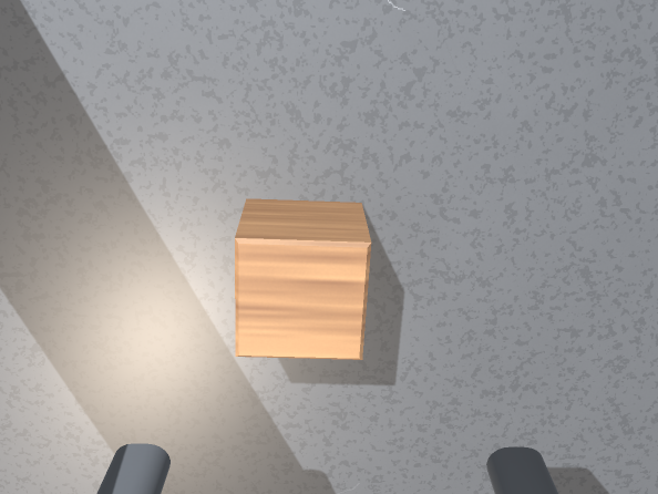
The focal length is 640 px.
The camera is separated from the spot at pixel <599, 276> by 0.254 metres.
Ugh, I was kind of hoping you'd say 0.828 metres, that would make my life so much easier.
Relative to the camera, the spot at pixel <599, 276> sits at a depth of 0.254 metres.
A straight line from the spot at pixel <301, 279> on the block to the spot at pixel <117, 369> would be 0.106 metres long.
